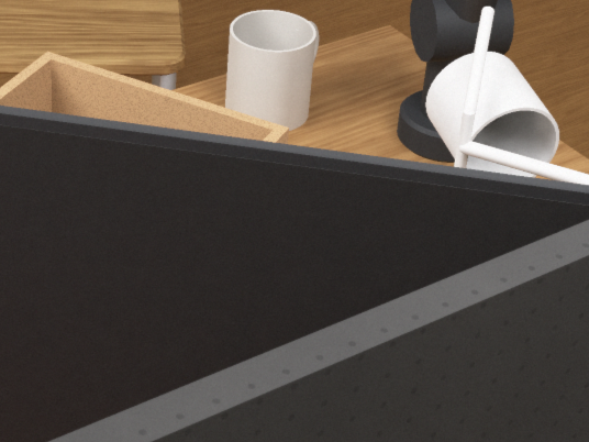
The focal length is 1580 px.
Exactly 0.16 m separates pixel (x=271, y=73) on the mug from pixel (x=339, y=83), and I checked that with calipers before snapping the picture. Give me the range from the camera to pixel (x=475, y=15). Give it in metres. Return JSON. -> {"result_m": 1.59}
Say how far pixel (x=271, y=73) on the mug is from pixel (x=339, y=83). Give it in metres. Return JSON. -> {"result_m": 0.16}
